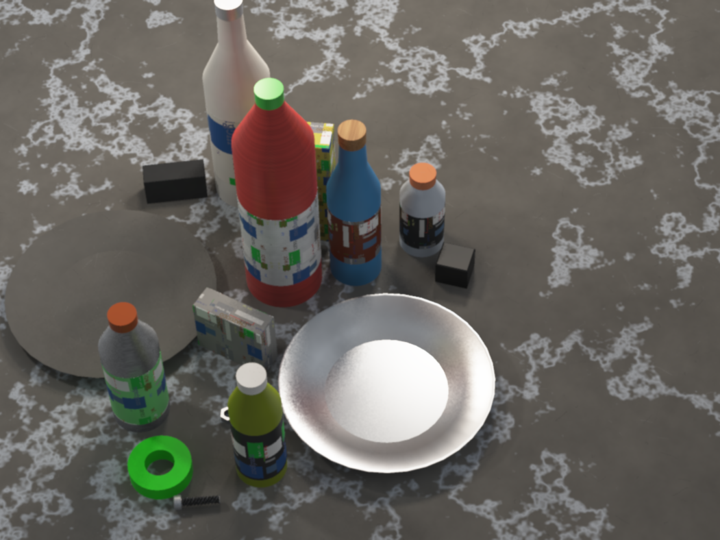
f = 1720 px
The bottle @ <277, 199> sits 6 ft from the camera.
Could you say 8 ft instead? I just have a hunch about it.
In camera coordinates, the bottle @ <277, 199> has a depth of 6 ft.
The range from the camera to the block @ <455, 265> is 6 ft.
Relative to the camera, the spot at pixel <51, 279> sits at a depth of 7 ft.
